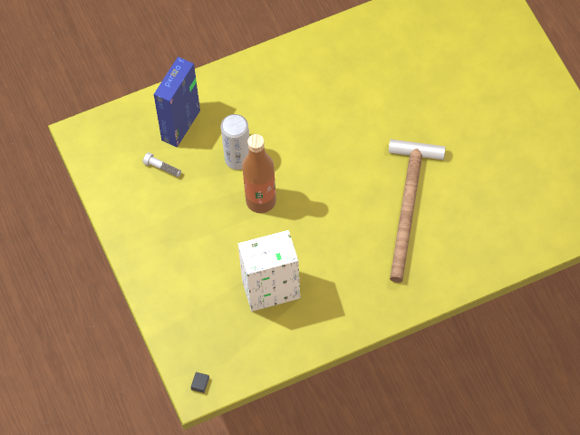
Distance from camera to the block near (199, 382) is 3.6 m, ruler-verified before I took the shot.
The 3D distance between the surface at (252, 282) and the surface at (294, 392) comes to 1.04 m.
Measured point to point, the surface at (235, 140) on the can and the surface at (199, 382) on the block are 0.47 m apart.
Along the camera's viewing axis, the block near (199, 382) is 3.6 m out.
